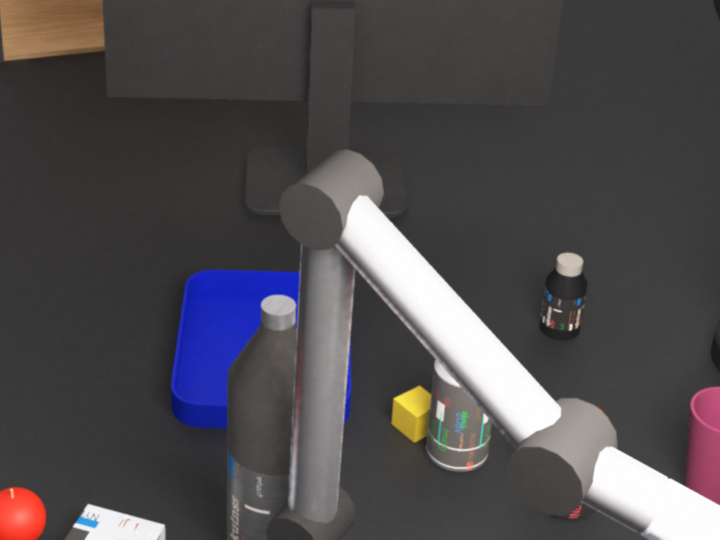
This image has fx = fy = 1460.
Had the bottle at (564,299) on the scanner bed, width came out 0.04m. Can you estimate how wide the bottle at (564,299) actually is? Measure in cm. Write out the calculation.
True size = 4.0 cm (from the question)
Answer: 4.0 cm
